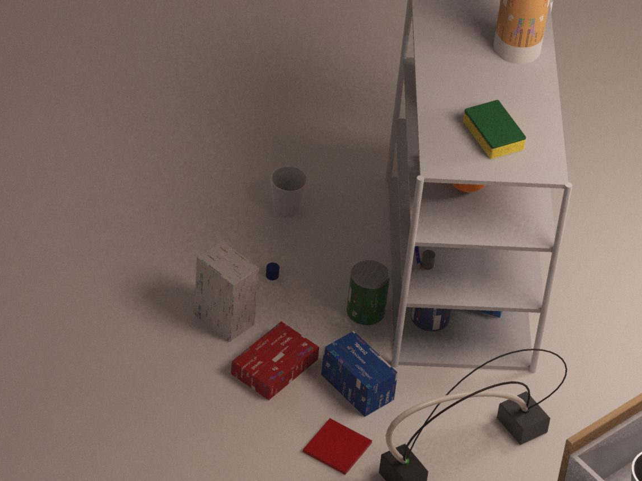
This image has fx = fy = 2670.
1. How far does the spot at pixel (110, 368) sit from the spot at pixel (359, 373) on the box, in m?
0.47
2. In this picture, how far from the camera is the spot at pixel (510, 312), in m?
5.13
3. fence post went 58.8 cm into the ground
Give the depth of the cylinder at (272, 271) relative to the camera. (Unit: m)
5.14
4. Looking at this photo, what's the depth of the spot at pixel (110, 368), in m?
4.97
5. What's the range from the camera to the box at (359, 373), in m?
4.9
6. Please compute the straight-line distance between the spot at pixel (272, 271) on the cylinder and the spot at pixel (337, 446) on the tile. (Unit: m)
0.43
